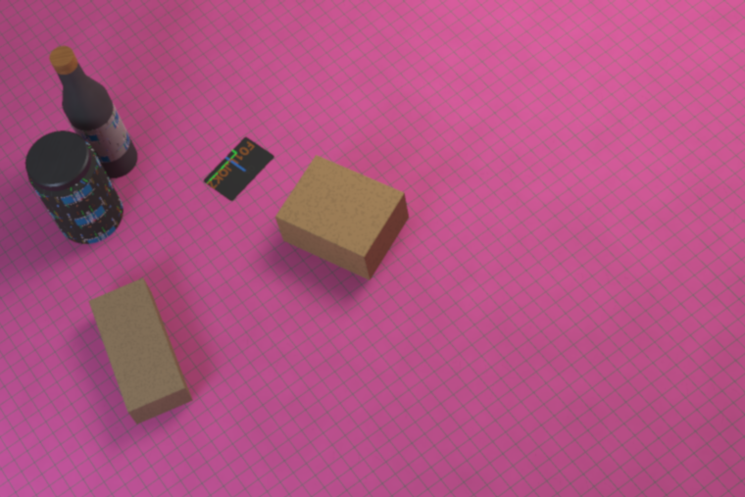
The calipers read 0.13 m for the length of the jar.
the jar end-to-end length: 0.13 m.
